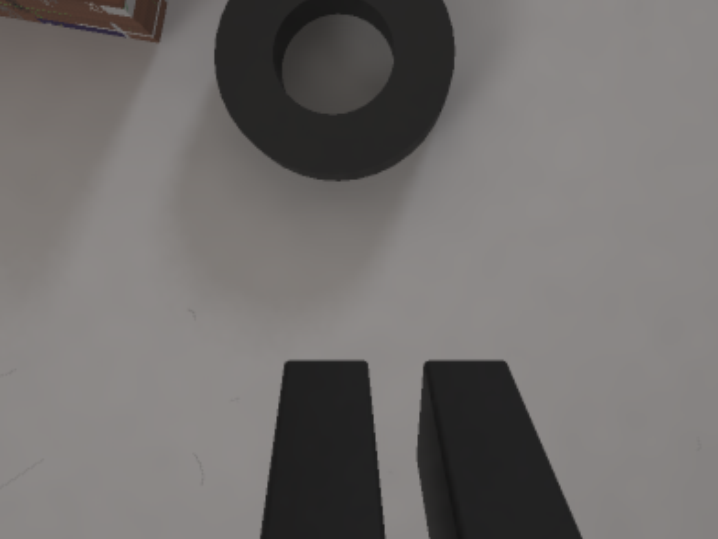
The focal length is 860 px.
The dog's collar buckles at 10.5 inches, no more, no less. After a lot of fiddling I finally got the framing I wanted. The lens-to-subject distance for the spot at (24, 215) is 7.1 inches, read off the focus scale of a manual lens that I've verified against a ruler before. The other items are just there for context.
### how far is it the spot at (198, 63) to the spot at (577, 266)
~3.5 inches

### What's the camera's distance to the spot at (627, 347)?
~6.9 inches

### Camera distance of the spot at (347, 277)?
~7 inches

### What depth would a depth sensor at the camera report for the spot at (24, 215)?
7.1 inches

